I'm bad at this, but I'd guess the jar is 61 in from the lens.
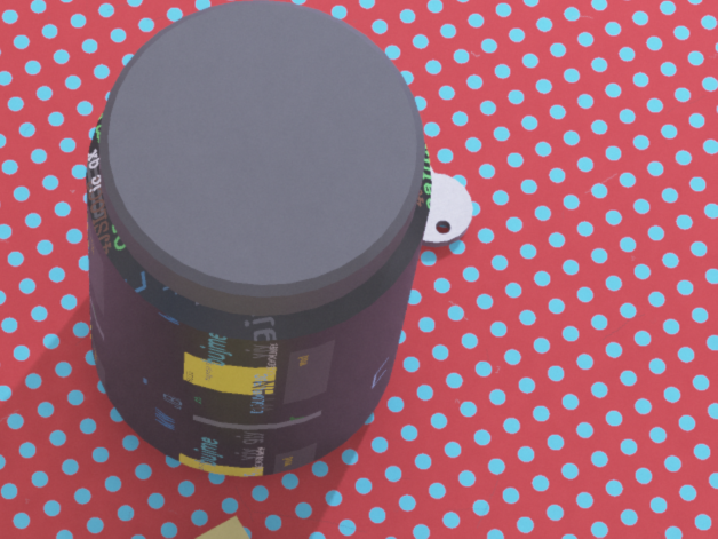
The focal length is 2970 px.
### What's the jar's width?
Around 2.9 in, I'd say.

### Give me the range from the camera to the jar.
Maybe 25.1 in.

